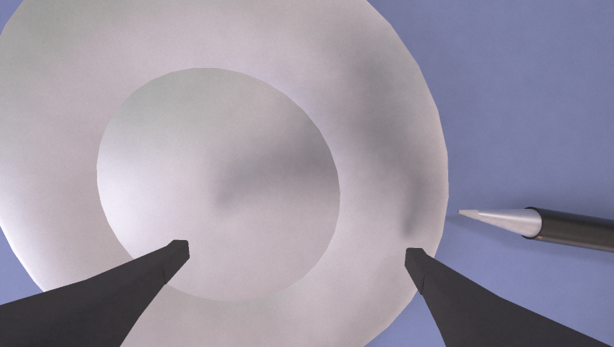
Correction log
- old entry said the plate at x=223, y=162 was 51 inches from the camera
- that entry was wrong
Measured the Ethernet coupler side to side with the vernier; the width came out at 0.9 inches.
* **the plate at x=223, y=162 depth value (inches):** 5.5
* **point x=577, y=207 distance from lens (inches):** 5.5
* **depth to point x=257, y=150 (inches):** 5.4
